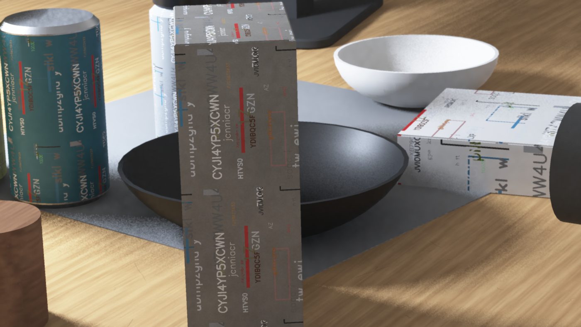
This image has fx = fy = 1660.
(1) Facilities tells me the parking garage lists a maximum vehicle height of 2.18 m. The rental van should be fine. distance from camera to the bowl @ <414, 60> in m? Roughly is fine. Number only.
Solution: 1.38
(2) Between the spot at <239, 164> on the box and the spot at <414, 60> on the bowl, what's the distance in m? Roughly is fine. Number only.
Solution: 0.56
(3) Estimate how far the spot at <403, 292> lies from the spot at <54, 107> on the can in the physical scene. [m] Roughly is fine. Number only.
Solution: 0.27
